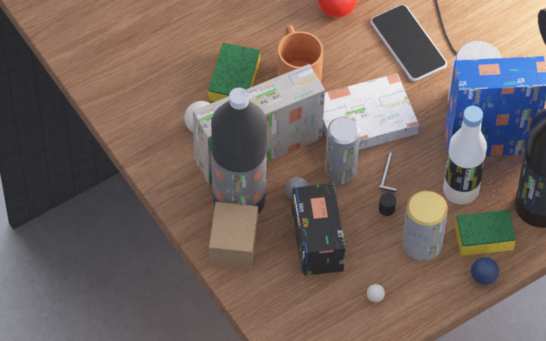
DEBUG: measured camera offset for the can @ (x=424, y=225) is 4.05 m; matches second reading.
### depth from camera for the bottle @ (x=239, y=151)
around 3.99 m

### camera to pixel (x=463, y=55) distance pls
around 4.23 m

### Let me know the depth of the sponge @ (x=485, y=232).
around 4.15 m

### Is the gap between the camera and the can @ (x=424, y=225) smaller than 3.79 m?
no

